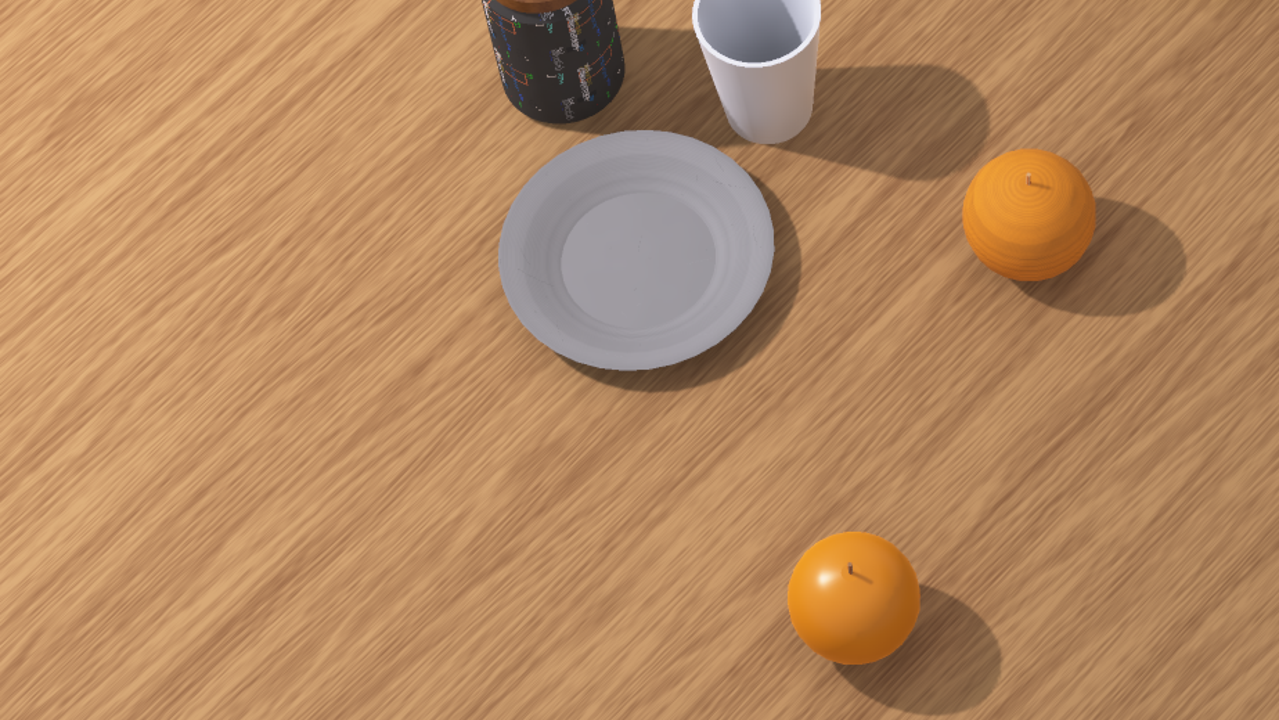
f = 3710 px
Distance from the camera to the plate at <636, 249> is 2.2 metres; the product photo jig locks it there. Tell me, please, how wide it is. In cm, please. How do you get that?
Distance = 220.0 cm (from the question)
Edges: (499, 250), (773, 250)
Size in the image = 773 - 499 = 274 px
Real size = distance * size in the image / focal length = 220.0 * 274 / 3710 = 16.2 cm
